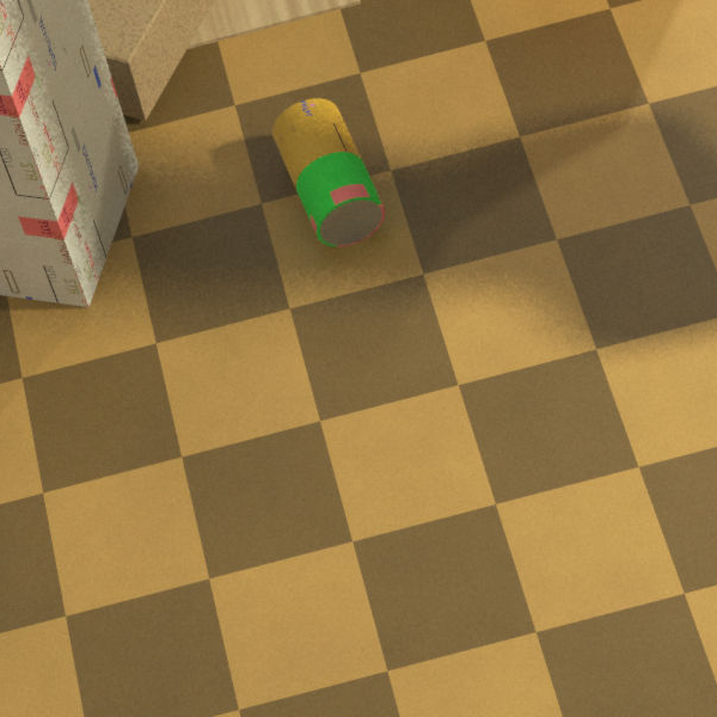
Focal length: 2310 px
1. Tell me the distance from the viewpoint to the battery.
The camera is 0.817 meters from the battery.
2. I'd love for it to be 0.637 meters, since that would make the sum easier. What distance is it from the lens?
Looks like 0.817 meters.
